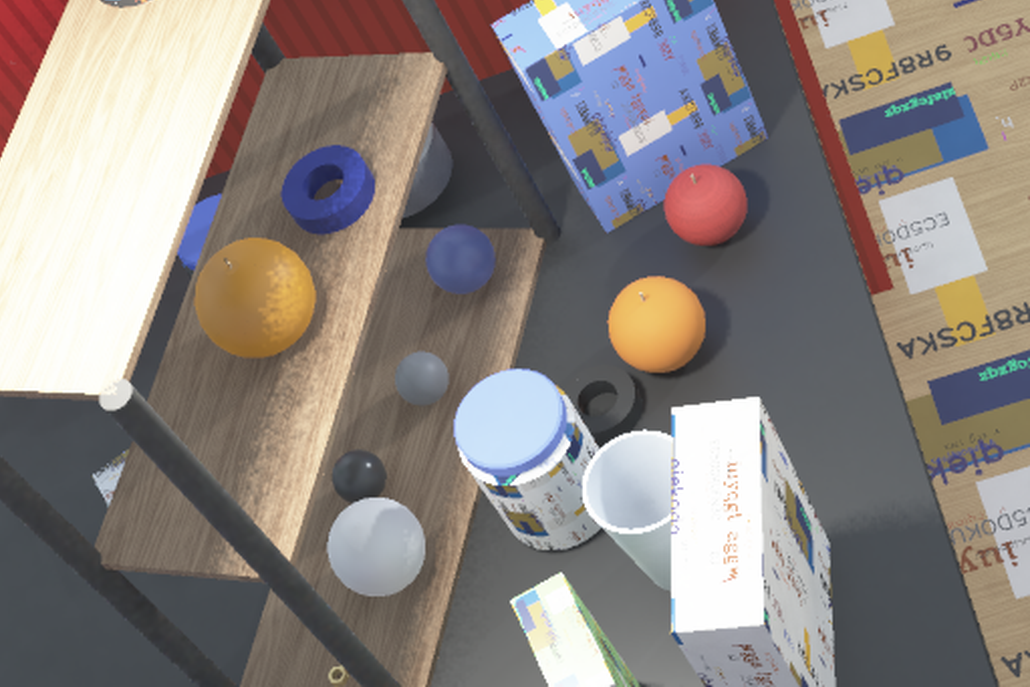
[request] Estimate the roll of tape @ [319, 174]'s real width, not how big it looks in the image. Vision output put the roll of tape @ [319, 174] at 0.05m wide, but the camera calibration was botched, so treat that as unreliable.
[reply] 0.07m.
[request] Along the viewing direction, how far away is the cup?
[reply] 1.53m.
